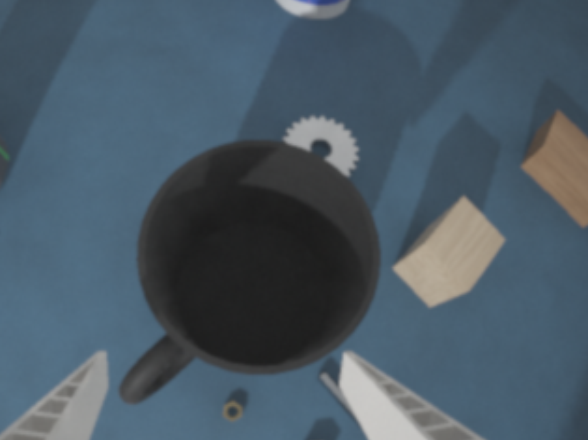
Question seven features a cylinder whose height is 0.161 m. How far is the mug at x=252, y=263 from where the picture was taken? approx. 0.241 m
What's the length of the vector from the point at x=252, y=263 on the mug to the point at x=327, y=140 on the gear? approx. 0.092 m
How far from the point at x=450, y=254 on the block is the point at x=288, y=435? approx. 0.128 m
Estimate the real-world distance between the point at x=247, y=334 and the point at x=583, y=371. approx. 0.243 m
